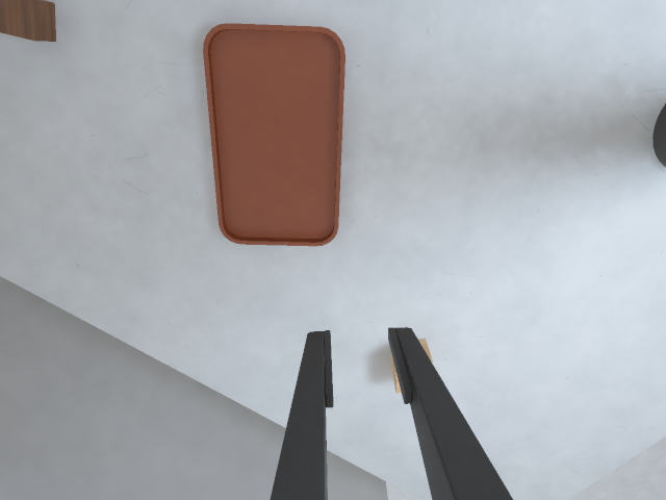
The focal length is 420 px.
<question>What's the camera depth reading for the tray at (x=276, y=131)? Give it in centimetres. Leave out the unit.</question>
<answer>36.4</answer>
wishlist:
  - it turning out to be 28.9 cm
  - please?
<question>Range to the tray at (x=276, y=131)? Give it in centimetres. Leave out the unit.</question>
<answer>36.4</answer>
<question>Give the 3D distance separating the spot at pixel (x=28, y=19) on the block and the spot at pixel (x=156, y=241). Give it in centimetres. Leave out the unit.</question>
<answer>19.6</answer>
